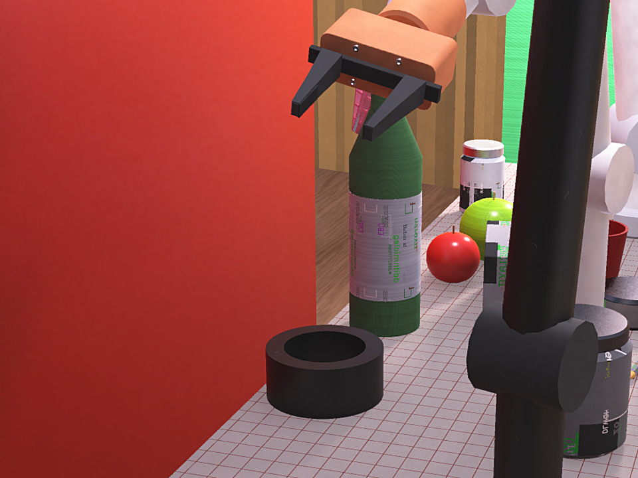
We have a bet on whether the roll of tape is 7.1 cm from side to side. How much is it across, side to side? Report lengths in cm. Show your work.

Distance ≈ 112.1 cm
Edges: (266, 371), (383, 371)
Apparent span = 383 - 266 = 117 px
Focal length ≈ 1230 px
Real span = distance * apparent span / focal length = 112.1 * 117 / 1230 = 10.7 cm
